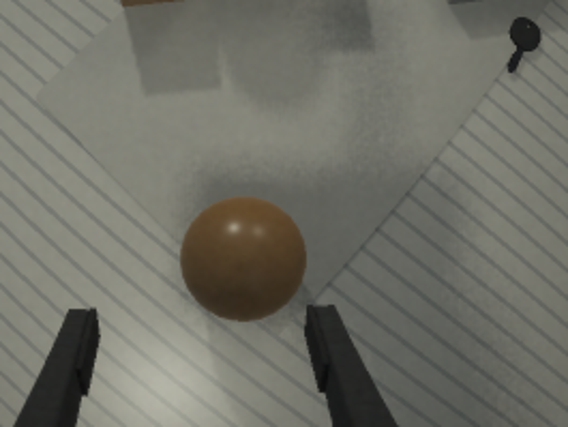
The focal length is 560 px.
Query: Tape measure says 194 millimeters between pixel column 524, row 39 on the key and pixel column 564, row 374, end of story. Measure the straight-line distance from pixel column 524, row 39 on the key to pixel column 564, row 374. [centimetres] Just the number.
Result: 19.4
